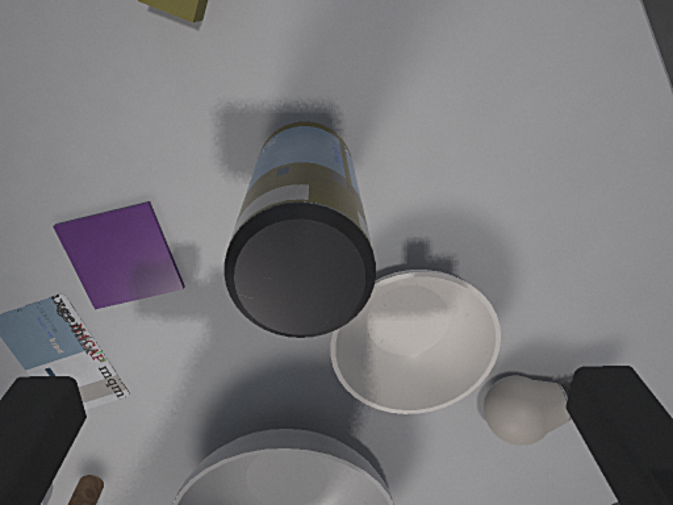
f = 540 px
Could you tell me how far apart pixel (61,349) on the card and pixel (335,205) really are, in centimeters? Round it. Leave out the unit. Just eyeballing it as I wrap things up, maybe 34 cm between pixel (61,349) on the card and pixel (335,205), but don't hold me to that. 26
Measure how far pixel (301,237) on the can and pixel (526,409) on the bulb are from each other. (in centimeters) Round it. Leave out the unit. 23
